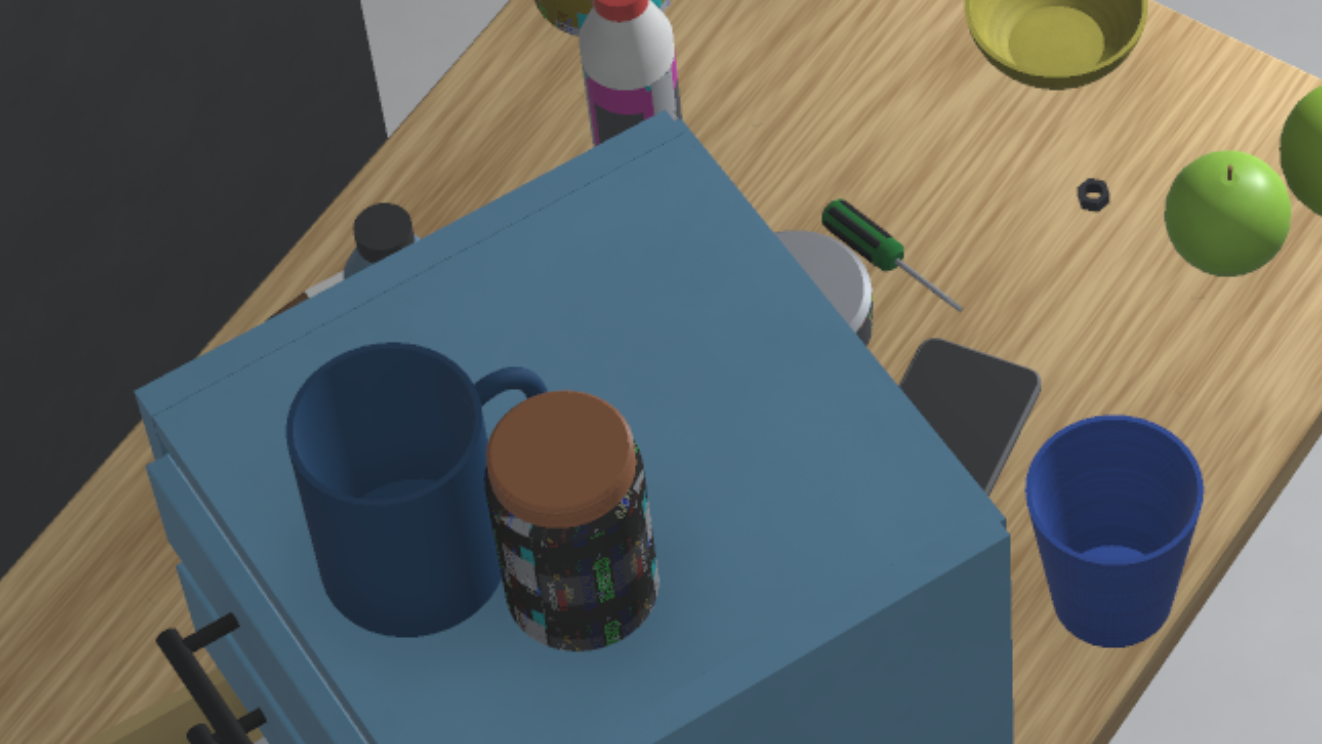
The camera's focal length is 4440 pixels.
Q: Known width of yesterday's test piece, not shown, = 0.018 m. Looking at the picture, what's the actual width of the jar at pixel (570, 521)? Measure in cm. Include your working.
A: Distance from the camera ≈ 188.7 cm
Opposite edges: (495, 531), (649, 509)
Size in pixels = sqrt((649 - 495)^2 + (531 - 509)^2) = 156 px
Actual size = distance from the camera * size in pixels / focal length = 188.7 * 156 / 4440 = 6.6 cm
